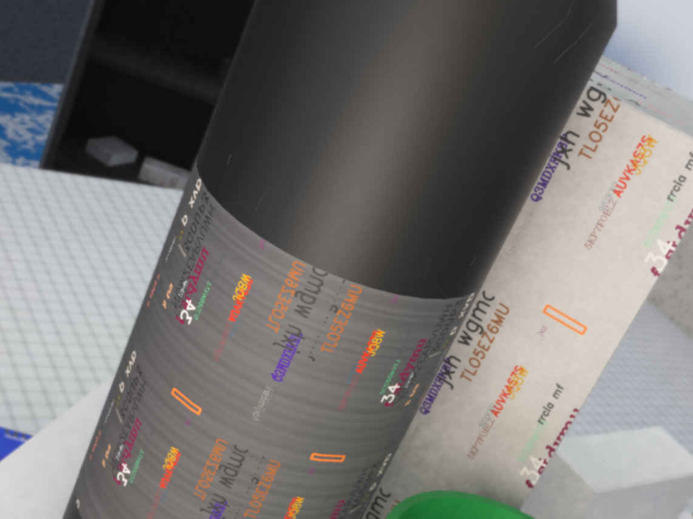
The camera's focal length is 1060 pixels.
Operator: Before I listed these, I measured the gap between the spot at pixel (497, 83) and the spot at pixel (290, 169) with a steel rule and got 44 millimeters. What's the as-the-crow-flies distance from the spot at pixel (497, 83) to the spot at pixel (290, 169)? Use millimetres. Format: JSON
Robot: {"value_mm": 44}
